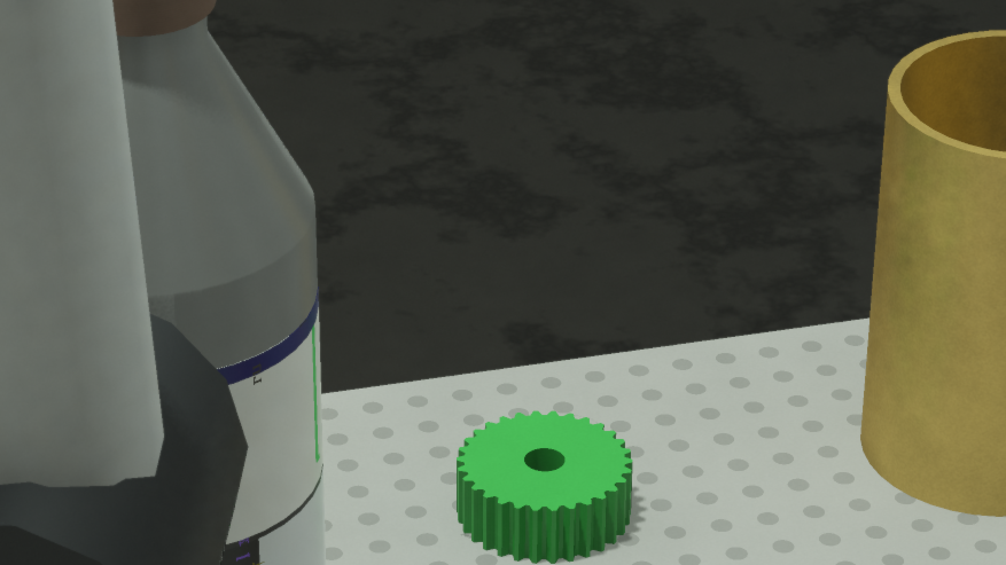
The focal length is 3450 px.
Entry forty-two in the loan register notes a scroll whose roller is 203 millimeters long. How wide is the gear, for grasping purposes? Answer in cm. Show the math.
Distance ≈ 84.9 cm
Opposite edges: (457, 487), (631, 487)
Apparent size = 631 − 457 = 174 px
Physical size = distance × apparent size / focal length = 84.9 × 174 / 3450 = 4.3 cm
